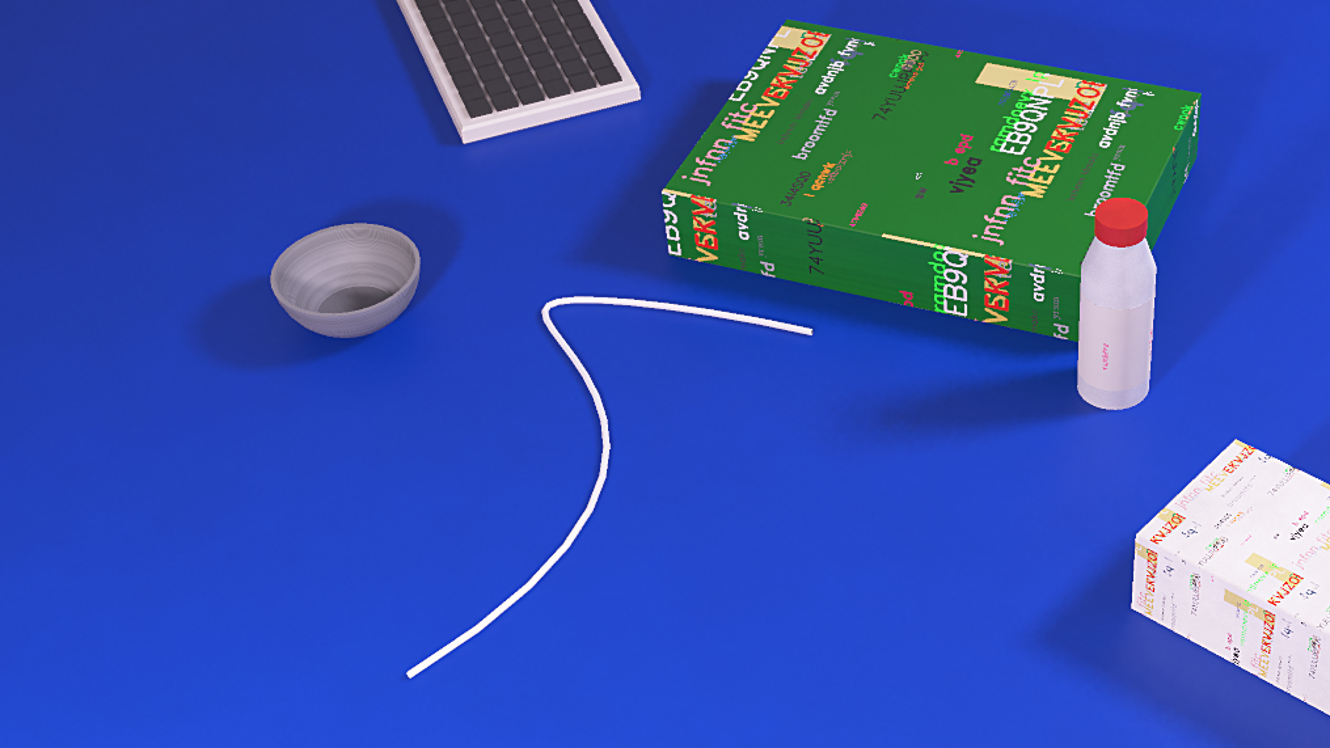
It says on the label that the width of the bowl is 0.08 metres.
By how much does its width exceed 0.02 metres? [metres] 0.06 metres
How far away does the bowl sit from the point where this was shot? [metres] 1.35 metres
